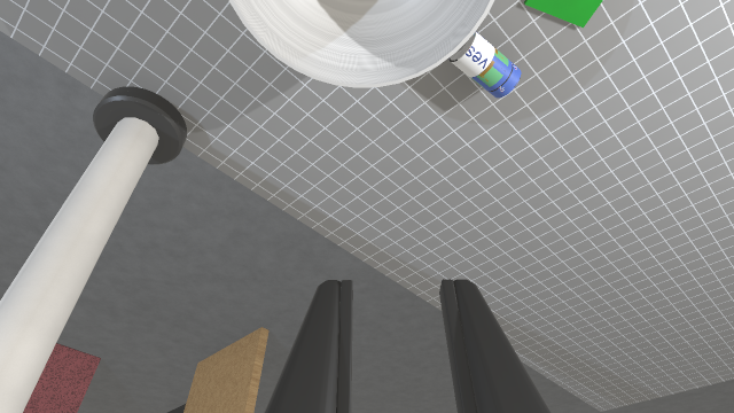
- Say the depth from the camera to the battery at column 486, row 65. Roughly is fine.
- 16 in
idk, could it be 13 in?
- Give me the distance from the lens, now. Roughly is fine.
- 16 in
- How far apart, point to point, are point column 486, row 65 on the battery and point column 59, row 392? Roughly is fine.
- 106 in
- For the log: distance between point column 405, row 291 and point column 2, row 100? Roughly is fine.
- 60 in
